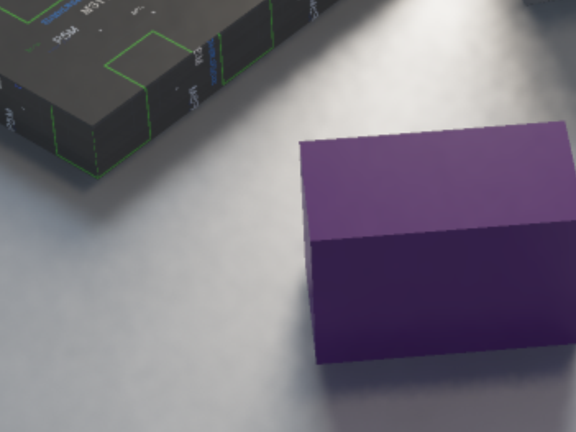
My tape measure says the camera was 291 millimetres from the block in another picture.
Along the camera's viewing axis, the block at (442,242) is 981 millimetres out.
